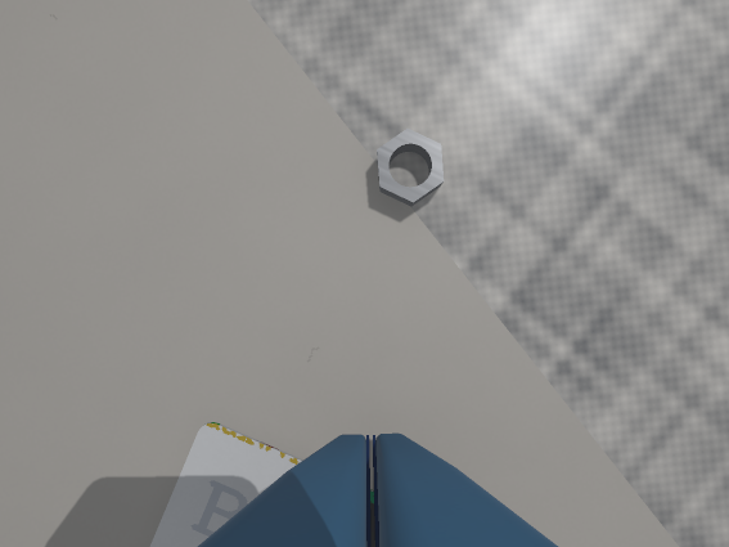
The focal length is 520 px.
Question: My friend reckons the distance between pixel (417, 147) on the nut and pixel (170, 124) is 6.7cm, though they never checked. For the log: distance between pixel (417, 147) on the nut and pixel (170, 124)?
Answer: 5.3cm

